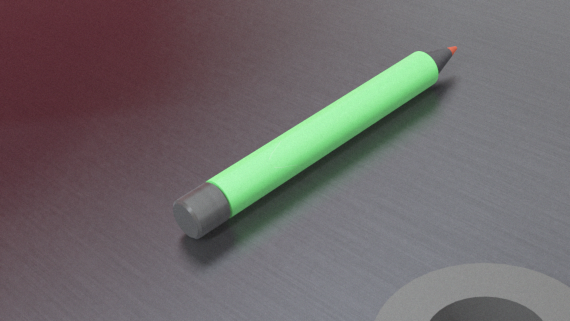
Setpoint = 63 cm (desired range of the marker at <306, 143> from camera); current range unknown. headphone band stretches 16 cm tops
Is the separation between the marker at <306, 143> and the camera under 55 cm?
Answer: yep
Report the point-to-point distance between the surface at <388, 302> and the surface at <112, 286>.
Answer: About 10 cm, straight-line.
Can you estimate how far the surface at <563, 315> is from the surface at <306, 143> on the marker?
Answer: I'd say 12 cm.
